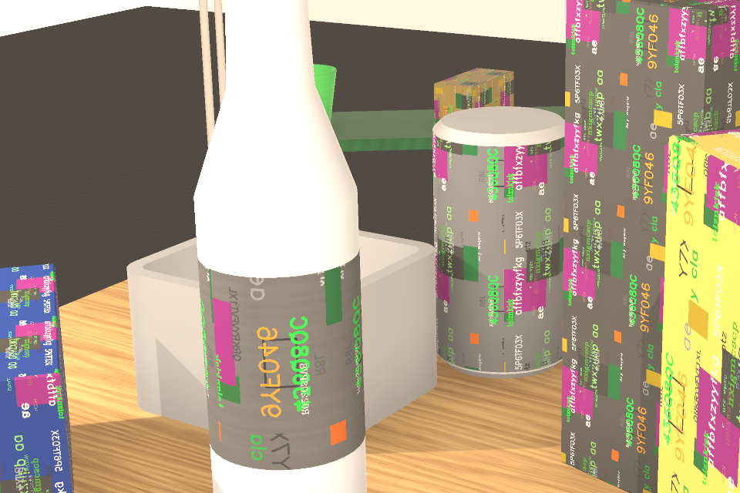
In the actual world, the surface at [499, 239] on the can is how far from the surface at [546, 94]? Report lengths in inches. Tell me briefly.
157.8 inches or so.

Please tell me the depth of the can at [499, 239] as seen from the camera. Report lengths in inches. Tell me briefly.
Approximately 28.2 inches.

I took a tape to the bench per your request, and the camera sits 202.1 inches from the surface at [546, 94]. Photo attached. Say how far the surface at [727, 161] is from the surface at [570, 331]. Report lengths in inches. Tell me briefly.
Straight line: 11.1 inches.

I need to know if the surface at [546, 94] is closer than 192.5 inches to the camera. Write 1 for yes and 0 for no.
0

